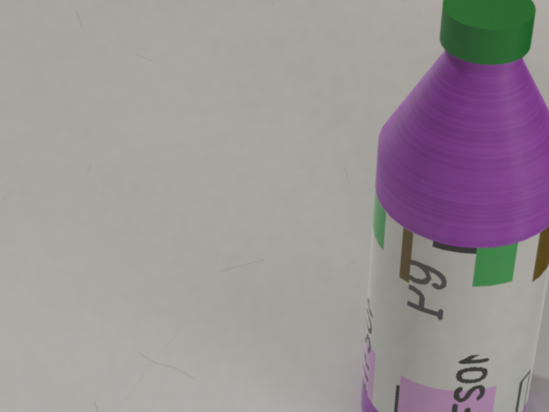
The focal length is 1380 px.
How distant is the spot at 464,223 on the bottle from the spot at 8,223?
Just about 0.268 meters.
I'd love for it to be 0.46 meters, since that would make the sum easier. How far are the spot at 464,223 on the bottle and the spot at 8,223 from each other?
That's roughly 0.268 meters.
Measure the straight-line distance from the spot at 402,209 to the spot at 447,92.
~0.044 meters
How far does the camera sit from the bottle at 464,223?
That's 0.461 meters.
